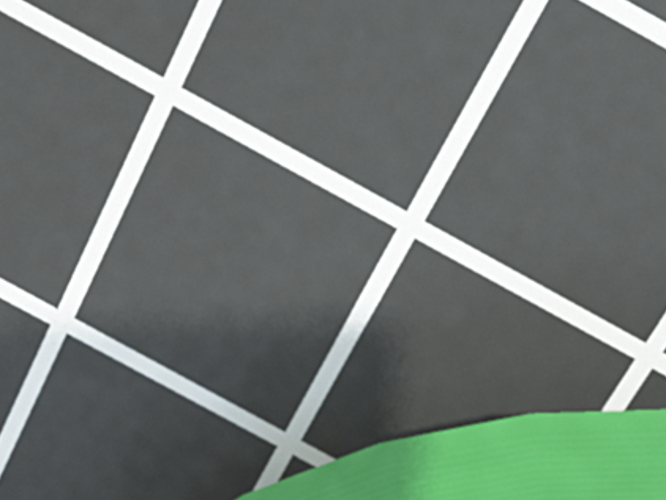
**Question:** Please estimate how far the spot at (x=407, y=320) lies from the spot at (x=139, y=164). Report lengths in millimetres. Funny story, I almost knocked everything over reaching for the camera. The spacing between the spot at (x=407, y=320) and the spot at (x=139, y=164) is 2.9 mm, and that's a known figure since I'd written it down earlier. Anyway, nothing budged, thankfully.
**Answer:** About 52 mm, going by the photo. Is 2.9 mm a typo?

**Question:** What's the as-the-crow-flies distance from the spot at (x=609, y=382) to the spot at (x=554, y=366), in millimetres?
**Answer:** Looks like 10 mm.

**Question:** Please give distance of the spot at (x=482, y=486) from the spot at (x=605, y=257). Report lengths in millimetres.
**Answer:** Approximately 42 mm.

